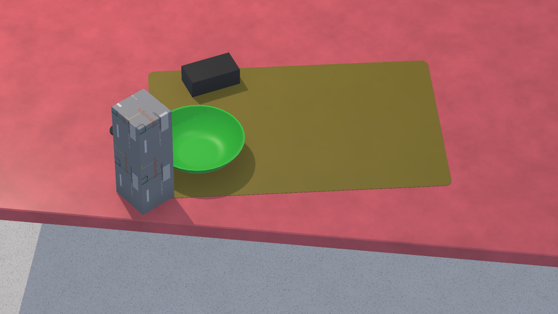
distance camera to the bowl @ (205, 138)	3.29 m
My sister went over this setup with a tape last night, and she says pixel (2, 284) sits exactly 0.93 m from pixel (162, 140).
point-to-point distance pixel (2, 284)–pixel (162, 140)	0.93 m
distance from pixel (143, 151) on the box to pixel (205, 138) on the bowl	0.23 m
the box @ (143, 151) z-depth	2.9 m
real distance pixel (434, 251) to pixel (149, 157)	0.46 m
